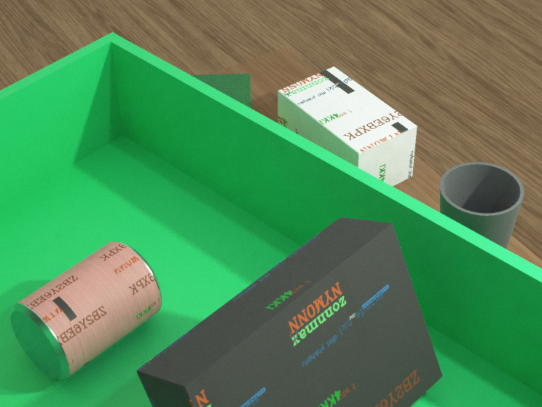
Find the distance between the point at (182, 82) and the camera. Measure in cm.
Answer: 103.9
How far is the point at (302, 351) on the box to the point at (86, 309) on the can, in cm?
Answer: 20.4
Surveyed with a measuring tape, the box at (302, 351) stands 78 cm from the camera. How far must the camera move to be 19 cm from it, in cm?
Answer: 59
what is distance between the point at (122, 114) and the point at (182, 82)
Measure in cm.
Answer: 13.5
